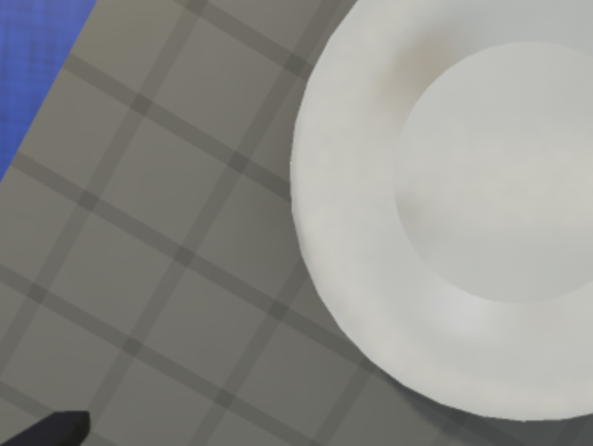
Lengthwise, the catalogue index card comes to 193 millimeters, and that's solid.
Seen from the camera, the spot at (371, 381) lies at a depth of 207 millimeters.
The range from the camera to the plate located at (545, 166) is 191 millimeters.
